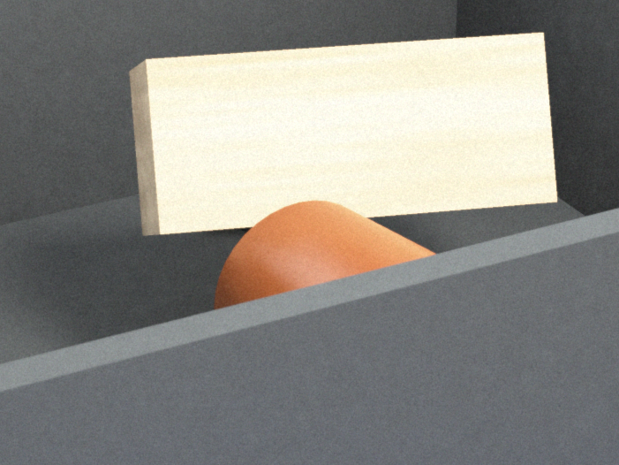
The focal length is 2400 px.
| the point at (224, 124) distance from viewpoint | 71.3 centimetres. |
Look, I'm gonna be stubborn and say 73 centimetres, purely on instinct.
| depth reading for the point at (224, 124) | 71.3 centimetres. |
